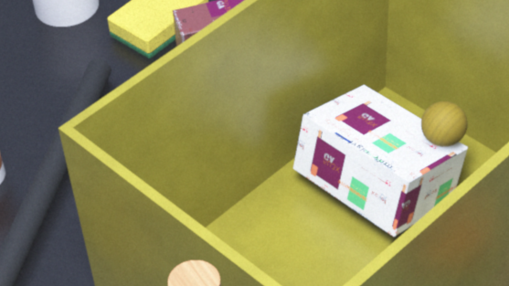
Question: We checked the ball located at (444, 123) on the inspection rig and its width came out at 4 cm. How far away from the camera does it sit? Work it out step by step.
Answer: True span ~ 4.0 cm (as stated)
Opposite edges: (420, 124), (467, 124)
Apparent span = 467 - 420 = 47 px
Focal length ~ 1210 px
Distance = focal length * true span / apparent span = 1210 * 4.0 / 47 = 103.0 cm
